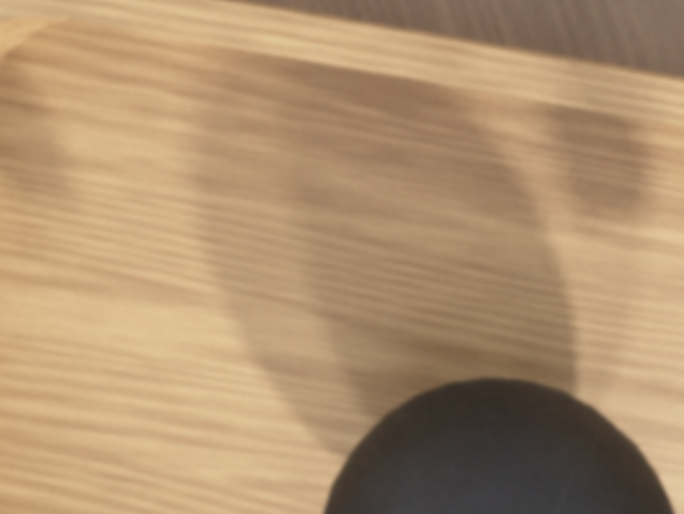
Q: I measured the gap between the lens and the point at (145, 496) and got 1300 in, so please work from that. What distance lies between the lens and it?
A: That 1300 in doesn't fit this picture. I'd estimate 7.8 in.
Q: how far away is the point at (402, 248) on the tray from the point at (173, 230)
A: approx. 1.9 in
